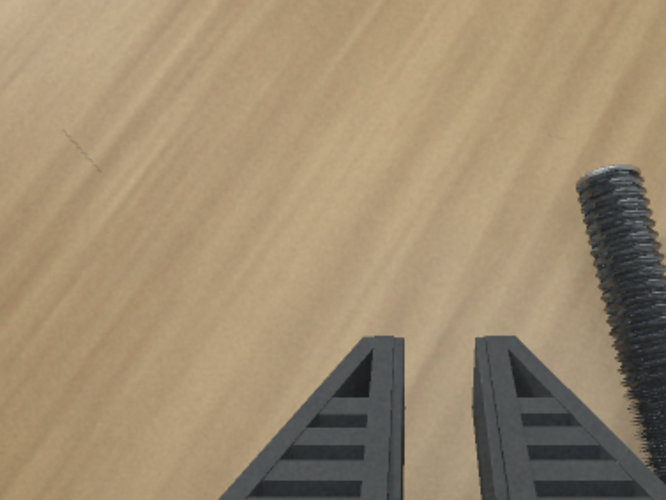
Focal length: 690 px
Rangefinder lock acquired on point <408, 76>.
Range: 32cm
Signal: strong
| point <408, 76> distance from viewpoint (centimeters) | 32 |
